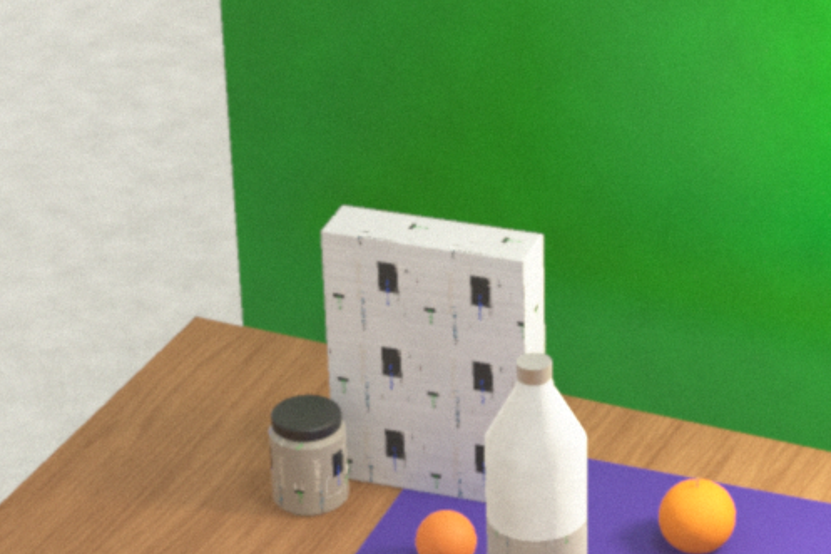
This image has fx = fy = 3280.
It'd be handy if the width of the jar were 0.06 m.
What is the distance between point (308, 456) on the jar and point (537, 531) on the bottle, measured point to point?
0.37 m
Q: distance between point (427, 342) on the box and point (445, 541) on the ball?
0.2 m
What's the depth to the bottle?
2.85 m
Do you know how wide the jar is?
0.07 m
